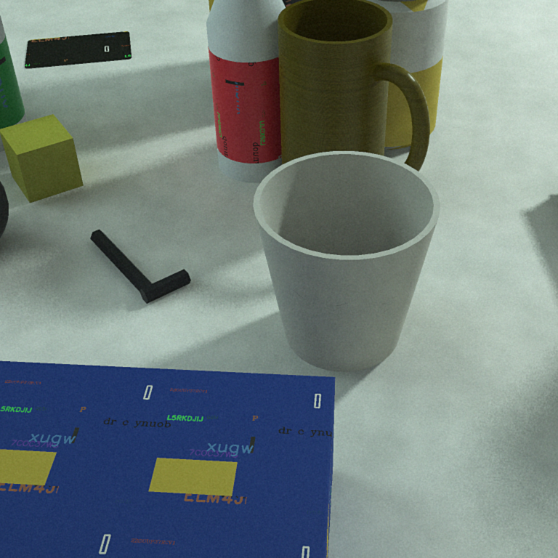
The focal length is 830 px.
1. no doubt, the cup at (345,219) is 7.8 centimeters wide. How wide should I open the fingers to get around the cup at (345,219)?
The stated value is 7.8 centimeters.
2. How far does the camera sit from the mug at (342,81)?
Depth: 46.2 centimeters.
